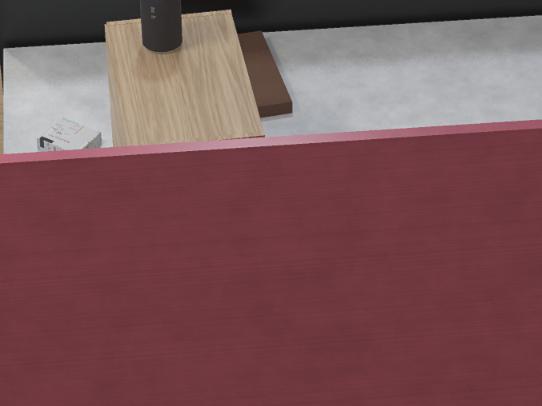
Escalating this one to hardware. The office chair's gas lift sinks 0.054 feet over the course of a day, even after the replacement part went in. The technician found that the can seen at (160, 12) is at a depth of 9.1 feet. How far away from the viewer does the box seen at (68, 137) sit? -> It's 9.9 feet away.
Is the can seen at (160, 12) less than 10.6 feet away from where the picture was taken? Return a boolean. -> True
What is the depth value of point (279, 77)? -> 10.3 feet.
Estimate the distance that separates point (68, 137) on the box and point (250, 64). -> Straight line: 1 foot.
